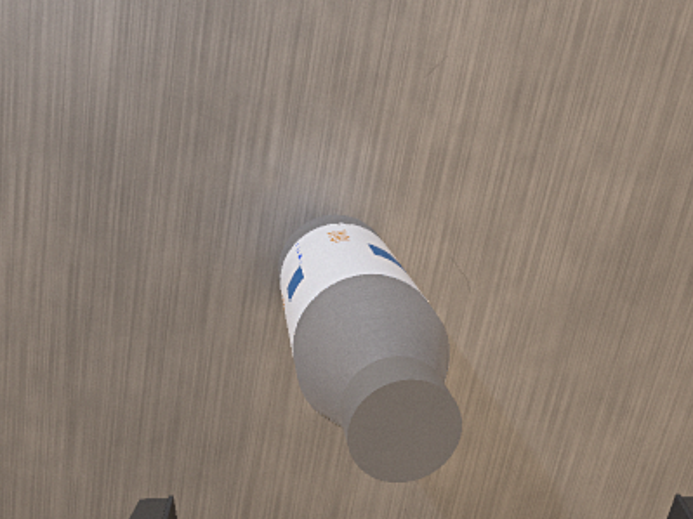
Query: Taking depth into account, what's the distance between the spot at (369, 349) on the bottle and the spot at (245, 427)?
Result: 147 millimeters.
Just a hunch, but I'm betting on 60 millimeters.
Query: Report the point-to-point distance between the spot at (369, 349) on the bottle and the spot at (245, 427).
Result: 147 millimeters.
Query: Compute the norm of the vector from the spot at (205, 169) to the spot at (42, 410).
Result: 129 millimeters.
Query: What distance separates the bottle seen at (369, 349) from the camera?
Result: 182 millimeters.
